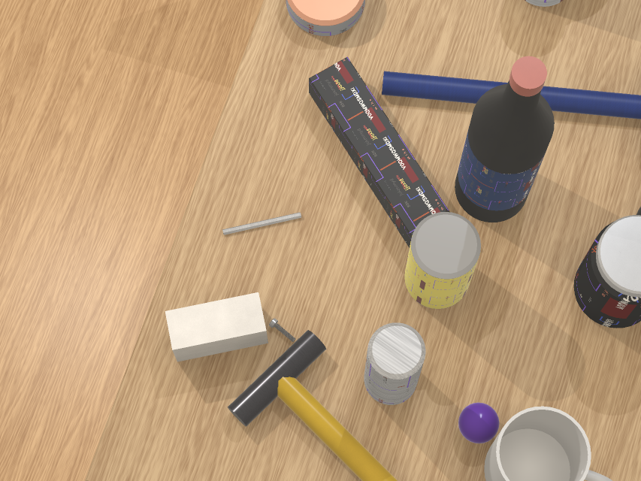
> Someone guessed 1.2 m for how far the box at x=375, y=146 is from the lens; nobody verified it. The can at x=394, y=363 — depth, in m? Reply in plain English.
1.38 m.
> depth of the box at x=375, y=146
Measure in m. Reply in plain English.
About 1.54 m from the camera.
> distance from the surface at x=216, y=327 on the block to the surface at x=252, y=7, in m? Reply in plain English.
I get 1.1 m.
